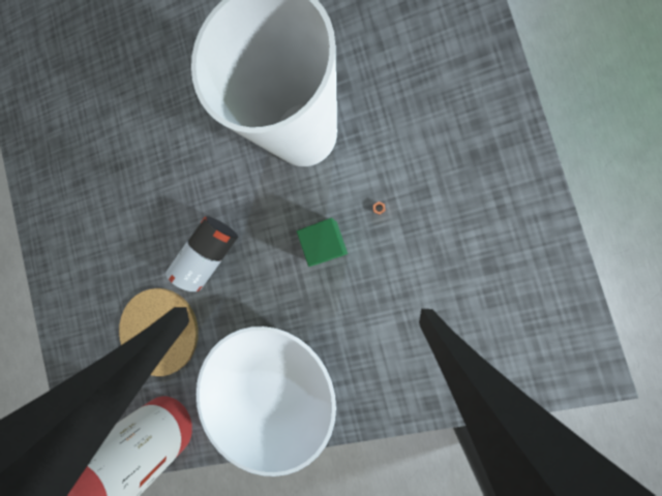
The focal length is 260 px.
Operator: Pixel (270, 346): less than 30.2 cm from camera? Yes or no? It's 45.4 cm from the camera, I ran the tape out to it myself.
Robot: no
